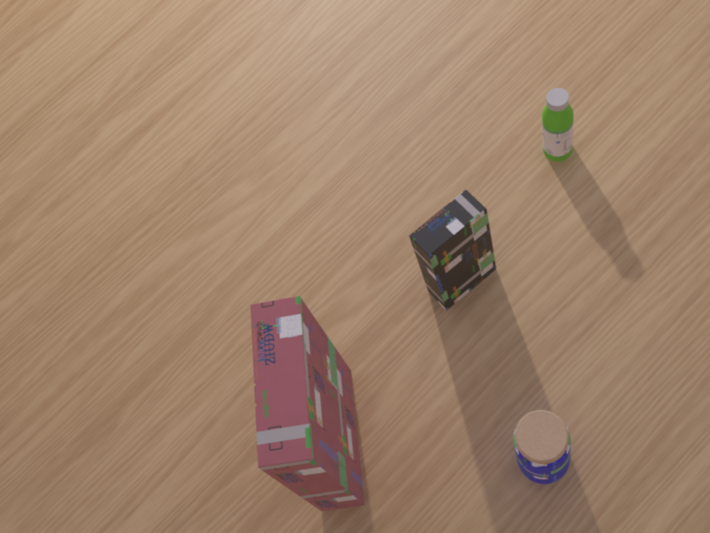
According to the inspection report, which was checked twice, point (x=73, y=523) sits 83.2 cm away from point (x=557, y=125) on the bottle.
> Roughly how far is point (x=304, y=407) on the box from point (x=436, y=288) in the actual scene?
30.6 cm.
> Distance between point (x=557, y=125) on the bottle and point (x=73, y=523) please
83.2 cm.
